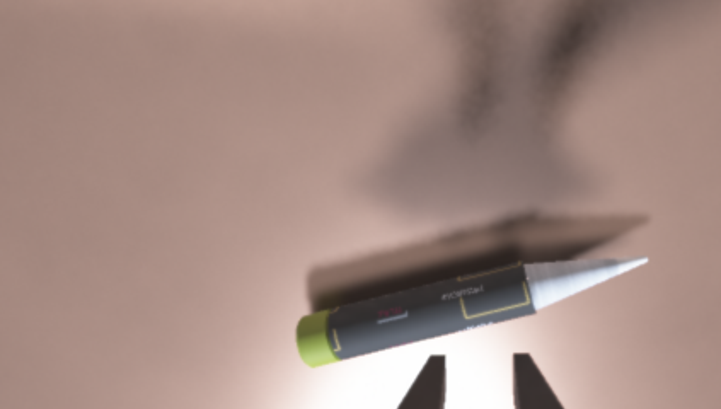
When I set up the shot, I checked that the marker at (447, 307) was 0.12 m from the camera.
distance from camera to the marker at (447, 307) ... 0.12 m
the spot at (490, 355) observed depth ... 0.135 m
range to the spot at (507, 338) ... 0.133 m
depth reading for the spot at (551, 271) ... 0.116 m
